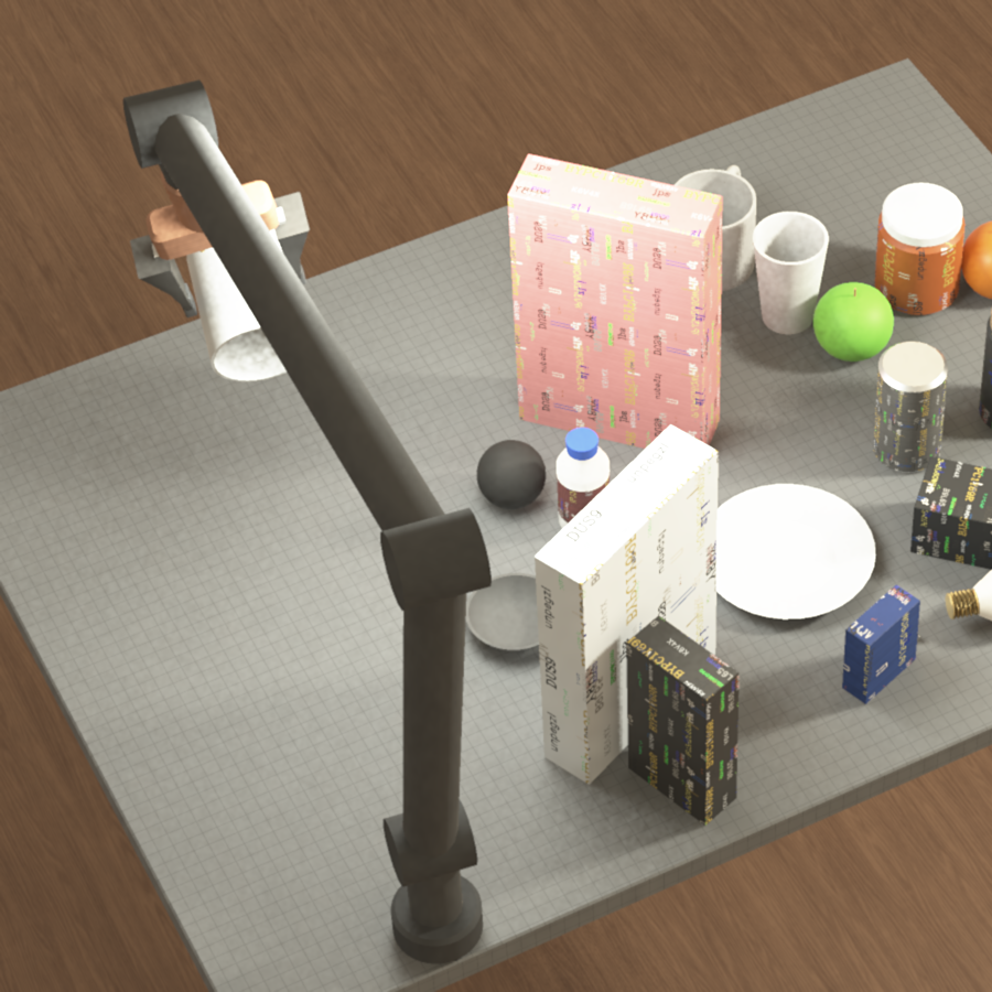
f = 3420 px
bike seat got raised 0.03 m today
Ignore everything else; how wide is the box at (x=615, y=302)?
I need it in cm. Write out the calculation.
Distance from the camera ≈ 321.0 cm
Opposite edges: (513, 300), (719, 303)
Apparent span = √((719 - 513)² + (303 - 300)²) = 206 px
Physical span = distance from the camera · apparent span / focal length = 321.0 · 206 / 3420 = 19.3 cm
